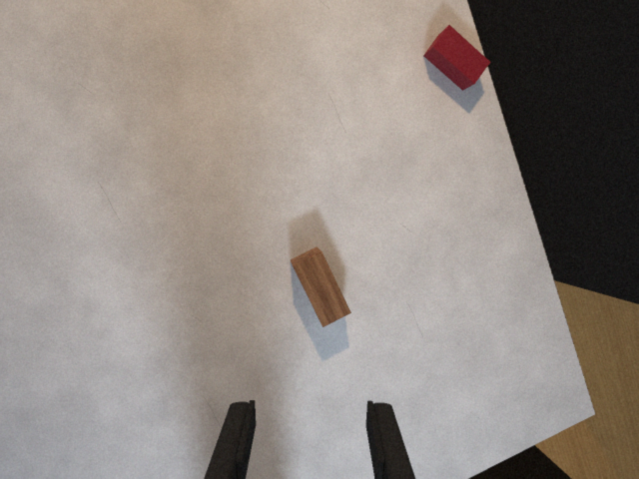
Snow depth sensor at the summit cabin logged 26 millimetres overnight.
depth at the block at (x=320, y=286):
366 millimetres
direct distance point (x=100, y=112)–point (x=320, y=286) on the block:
266 millimetres
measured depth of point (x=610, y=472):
1258 millimetres
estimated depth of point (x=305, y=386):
414 millimetres
